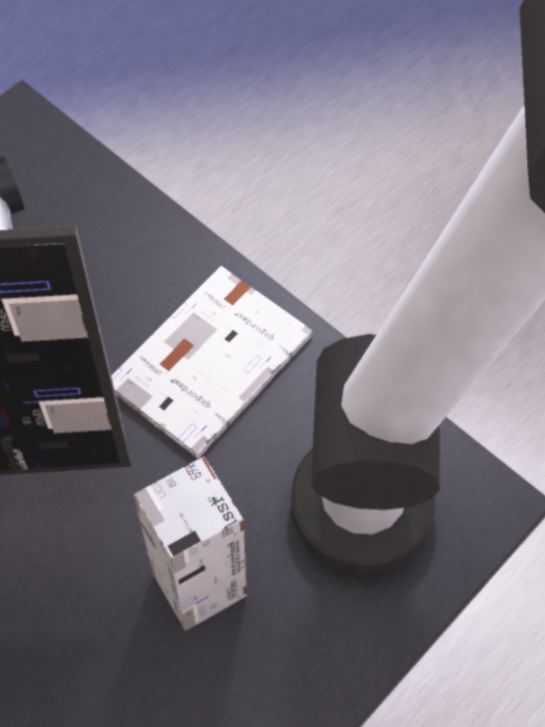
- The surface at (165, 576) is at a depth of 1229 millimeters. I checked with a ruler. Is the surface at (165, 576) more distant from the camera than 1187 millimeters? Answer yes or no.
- Yes.
